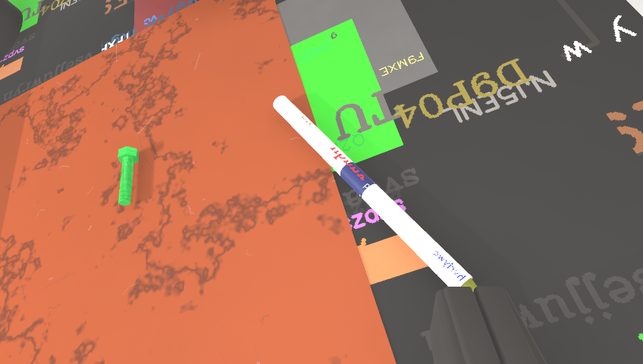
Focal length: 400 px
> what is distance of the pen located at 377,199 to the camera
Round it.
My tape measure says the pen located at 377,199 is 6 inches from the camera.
6 inches
